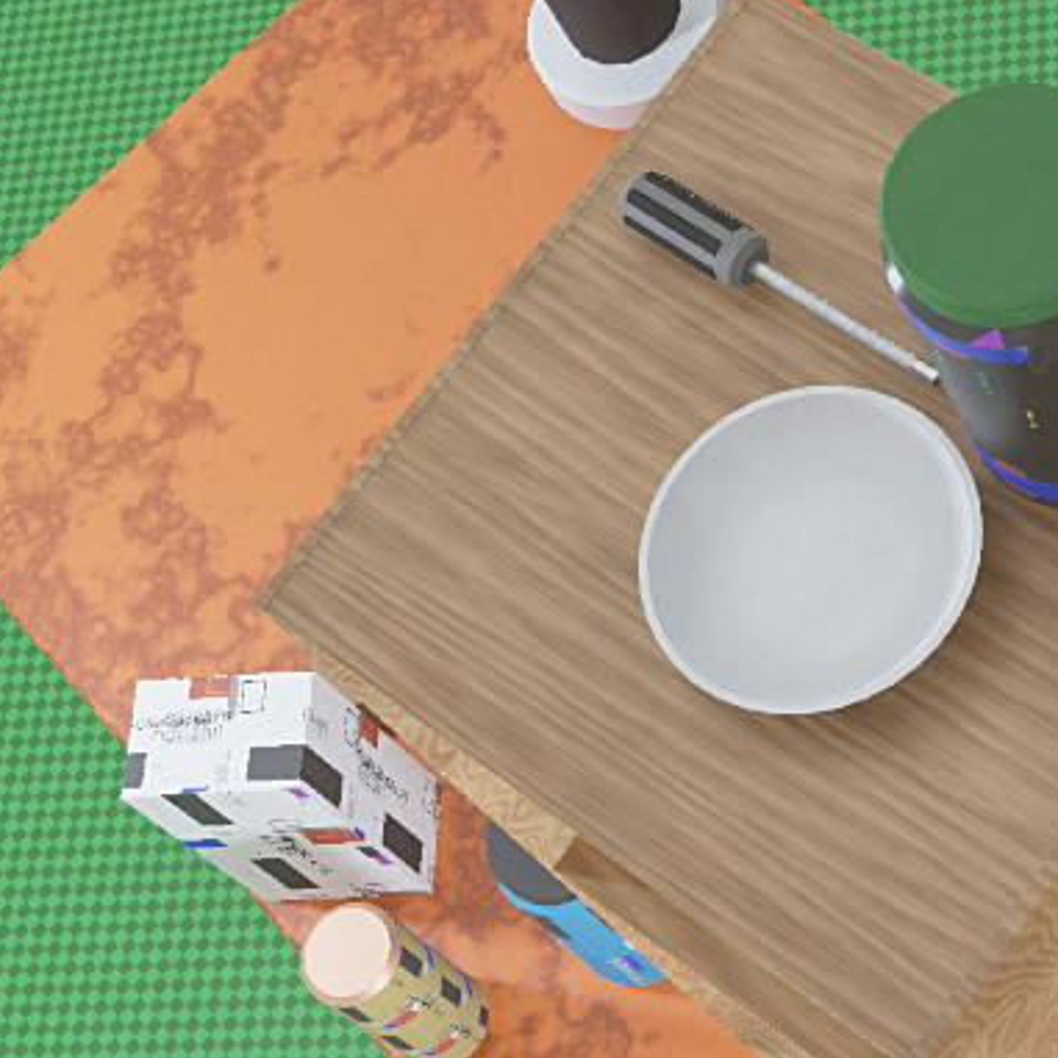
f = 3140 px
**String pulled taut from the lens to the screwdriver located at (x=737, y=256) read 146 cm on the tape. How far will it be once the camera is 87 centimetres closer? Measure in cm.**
It works out to 59 centimetres.

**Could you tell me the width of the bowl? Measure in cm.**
15.4 centimetres wide.

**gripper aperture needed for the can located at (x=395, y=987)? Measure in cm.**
6.9 centimetres wide.

